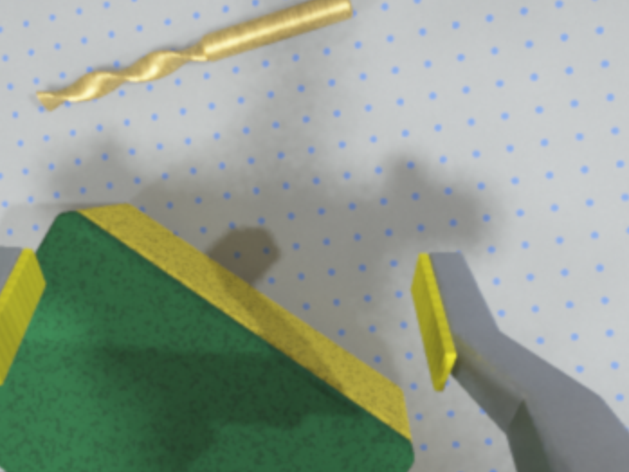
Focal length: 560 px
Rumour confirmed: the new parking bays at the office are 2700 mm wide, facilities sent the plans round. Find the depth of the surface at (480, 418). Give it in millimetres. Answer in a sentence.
The camera is separated from the surface at (480, 418) by 170 mm.

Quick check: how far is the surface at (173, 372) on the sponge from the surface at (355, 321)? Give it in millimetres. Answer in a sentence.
Going straight from the surface at (173, 372) on the sponge to the surface at (355, 321) covers 58 mm.

